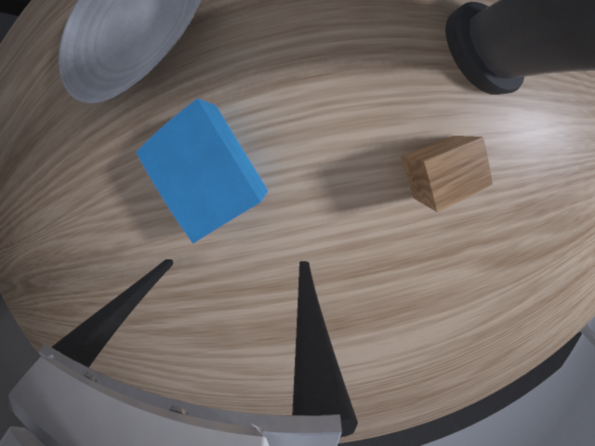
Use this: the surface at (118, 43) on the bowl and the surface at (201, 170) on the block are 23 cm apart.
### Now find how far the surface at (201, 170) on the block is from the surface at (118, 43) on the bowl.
23 cm

